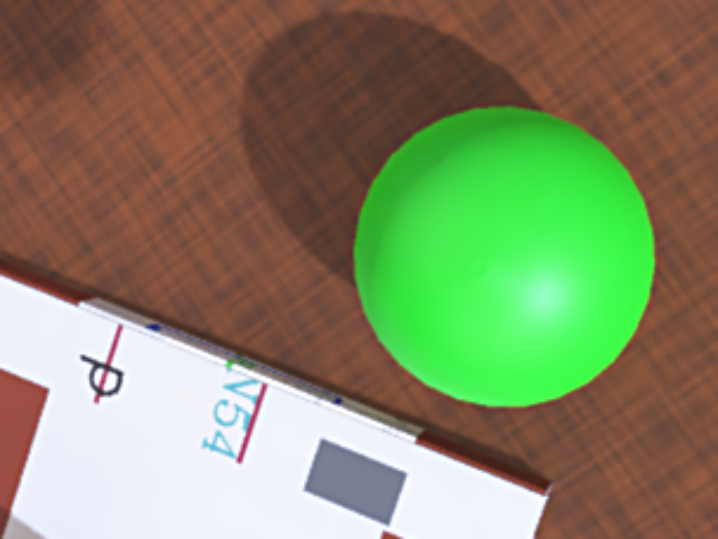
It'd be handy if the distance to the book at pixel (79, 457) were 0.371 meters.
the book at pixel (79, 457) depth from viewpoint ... 0.301 meters
